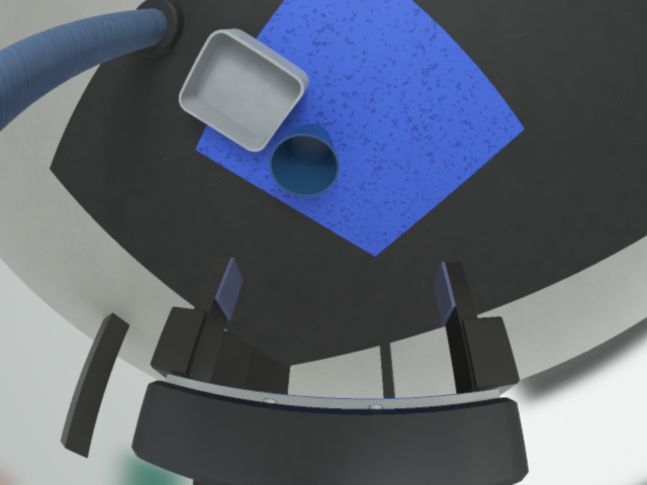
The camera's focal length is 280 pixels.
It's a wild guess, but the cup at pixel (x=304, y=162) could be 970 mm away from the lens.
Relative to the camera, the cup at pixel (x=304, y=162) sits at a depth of 412 mm.
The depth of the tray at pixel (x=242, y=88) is 342 mm.
